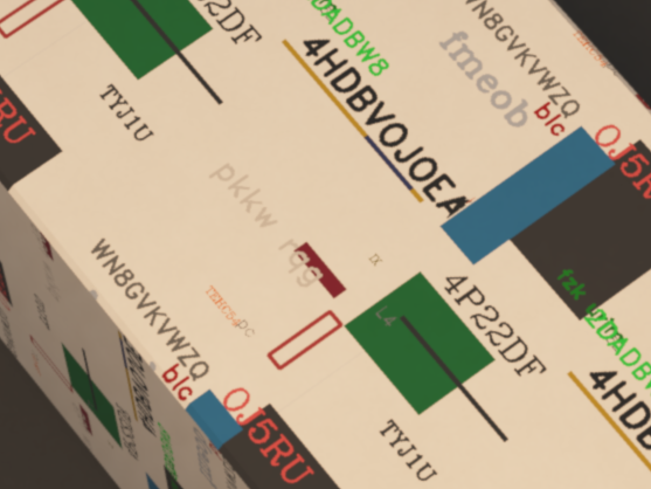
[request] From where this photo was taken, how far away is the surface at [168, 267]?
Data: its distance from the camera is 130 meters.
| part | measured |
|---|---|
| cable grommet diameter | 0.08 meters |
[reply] It looks closer to 0.5 meters, so I'd double-check that 130 meters.
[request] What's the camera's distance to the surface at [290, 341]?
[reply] 0.5 meters
